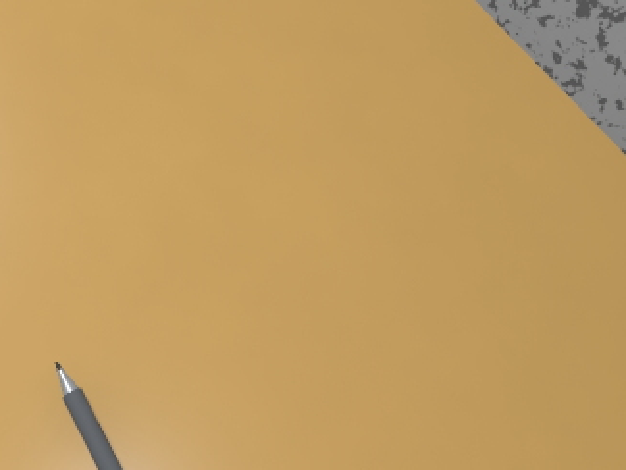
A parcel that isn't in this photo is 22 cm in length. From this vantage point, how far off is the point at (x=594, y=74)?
Approx. 60.7 cm.

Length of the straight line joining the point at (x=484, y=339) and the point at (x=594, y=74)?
Approx. 39.7 cm.

